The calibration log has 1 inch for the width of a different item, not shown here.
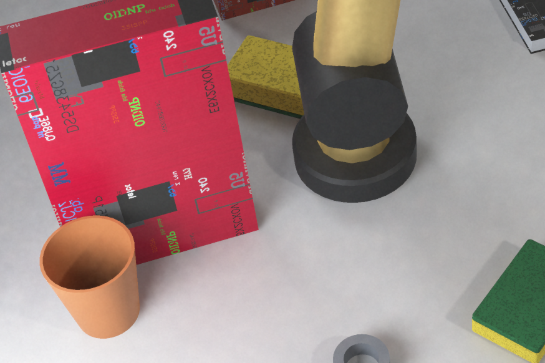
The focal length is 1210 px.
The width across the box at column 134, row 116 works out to 7 inches.
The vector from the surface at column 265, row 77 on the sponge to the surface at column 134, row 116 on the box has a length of 11 inches.
